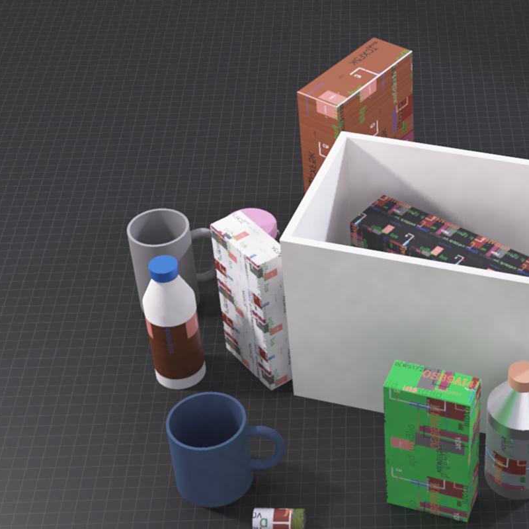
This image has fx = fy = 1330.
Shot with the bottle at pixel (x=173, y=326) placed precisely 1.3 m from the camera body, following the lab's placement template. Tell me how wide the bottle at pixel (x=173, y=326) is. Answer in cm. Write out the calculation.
Distance = 130.0 cm (your figure)
Edge pixels: (147, 326), (198, 318)
Apparent size = √((198 - 147)² + (326 - 318)²) = 52 px
Actual size = distance × apparent size / focal length = 130.0 × 52 / 1330 = 5.1 cm
